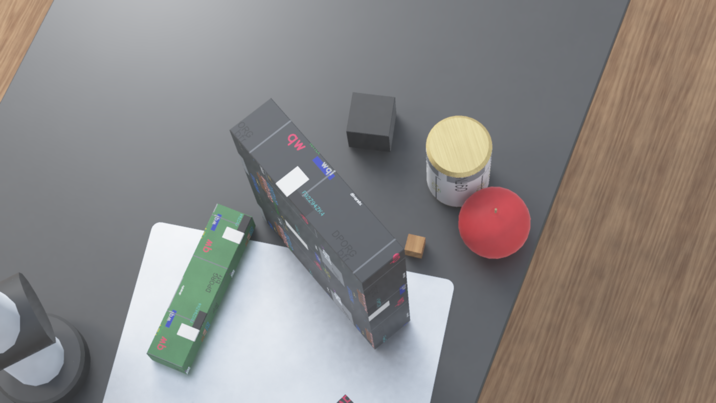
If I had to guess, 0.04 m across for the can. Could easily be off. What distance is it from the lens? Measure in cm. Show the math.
Real size: about 7.1 cm
Edge pixels: (426, 161), (490, 161)
Apparent size = 490 - 426 = 64 px
Focal length: about 1390 px
Depth = focal length * real size / apparent size = 1390 * 7.1 / 64 = 154.2 cm
